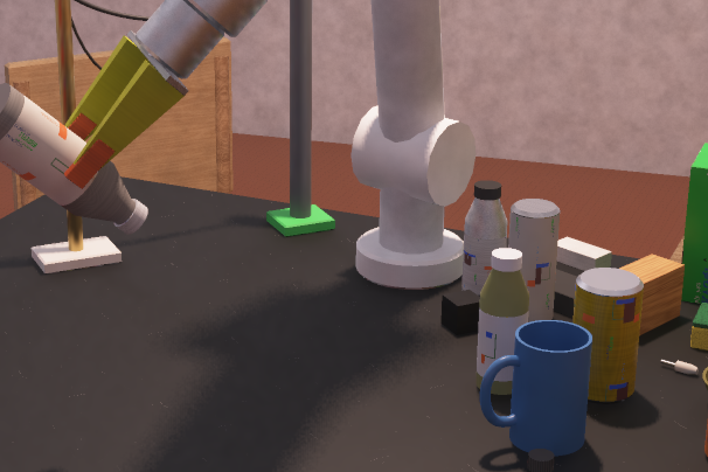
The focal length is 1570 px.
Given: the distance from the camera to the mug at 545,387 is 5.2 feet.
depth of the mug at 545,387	5.2 feet
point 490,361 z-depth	5.7 feet
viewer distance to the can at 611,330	5.5 feet
